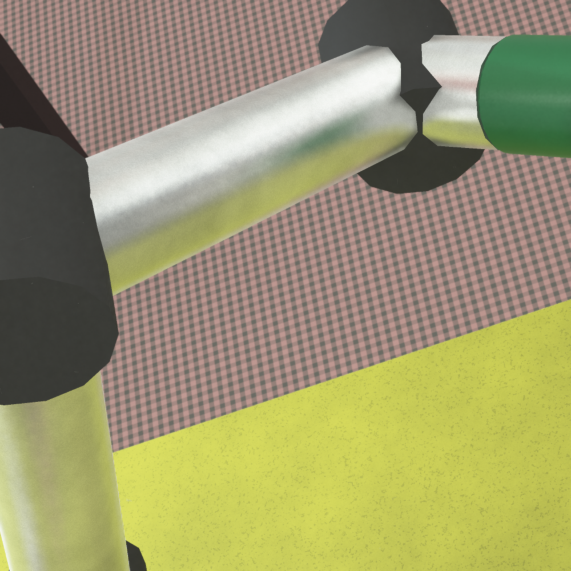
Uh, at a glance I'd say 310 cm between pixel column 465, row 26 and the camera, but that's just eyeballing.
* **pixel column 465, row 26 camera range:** 235.6 cm
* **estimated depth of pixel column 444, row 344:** 111.3 cm
